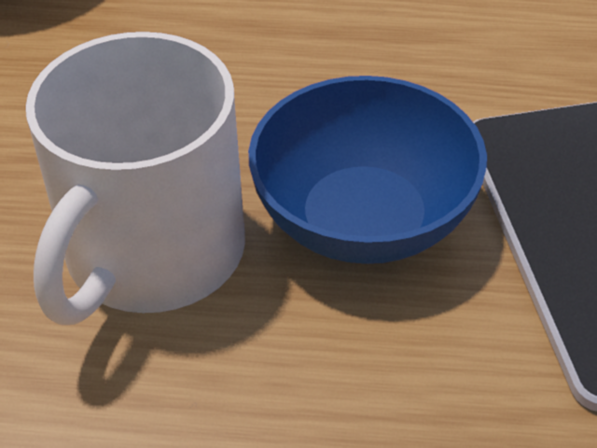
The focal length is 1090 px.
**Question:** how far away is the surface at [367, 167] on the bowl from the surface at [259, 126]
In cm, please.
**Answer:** 5.8cm

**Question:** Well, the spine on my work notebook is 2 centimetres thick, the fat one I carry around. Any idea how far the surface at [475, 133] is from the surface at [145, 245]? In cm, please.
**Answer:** 14.6cm

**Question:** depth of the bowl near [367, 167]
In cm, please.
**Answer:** 49cm

